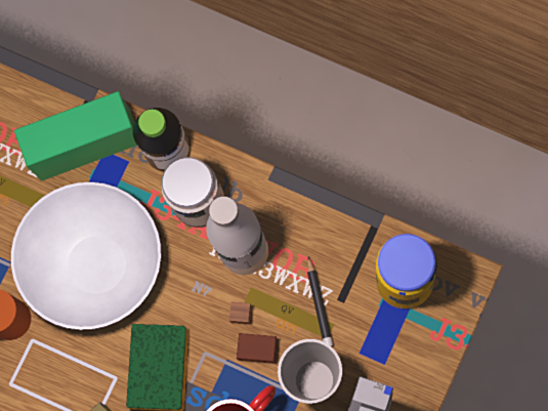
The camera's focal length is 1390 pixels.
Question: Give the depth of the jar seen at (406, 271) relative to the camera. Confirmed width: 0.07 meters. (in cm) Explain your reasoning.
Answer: Physical span ≈ 7.0 cm (from the question)
Edge pixels: (376, 271), (435, 271)
Apparent span = 435 - 376 = 59 px
Depth = focal length * physical span / apparent span = 1390 * 7.0 / 59 = 164.9 cm
